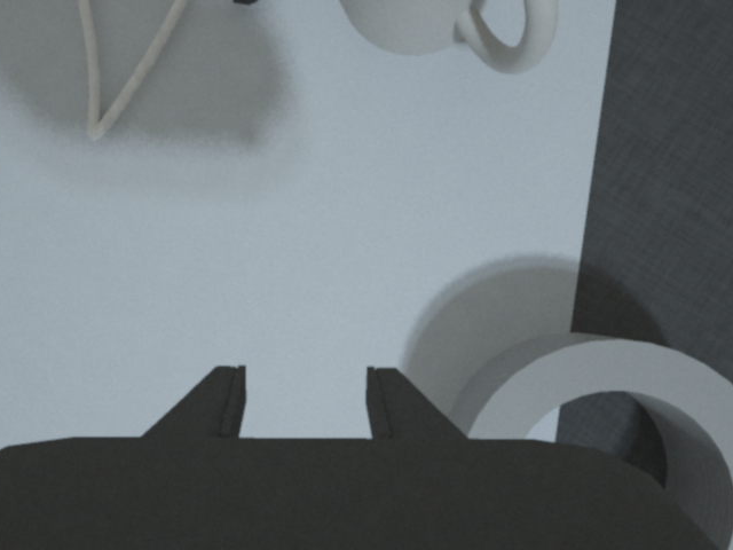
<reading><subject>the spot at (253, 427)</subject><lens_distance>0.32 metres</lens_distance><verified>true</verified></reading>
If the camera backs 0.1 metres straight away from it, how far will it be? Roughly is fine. 0.42 metres
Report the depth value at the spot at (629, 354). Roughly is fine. about 0.26 metres
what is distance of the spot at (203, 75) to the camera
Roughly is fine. about 0.33 metres
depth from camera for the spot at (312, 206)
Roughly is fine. about 0.32 metres
